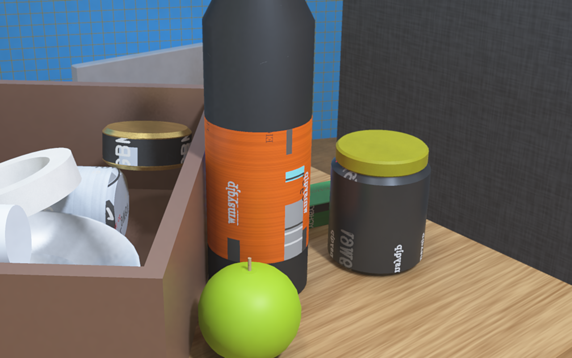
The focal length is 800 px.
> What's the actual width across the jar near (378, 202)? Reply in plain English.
The jar near (378, 202) has a width of 0.087 m.
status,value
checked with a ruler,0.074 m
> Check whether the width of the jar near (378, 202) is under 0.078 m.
Yep.
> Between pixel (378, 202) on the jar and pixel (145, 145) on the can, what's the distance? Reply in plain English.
The 3D distance between pixel (378, 202) on the jar and pixel (145, 145) on the can comes to 0.186 m.
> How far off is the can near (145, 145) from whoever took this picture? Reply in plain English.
The camera sees the can near (145, 145) at a depth of 0.619 m.
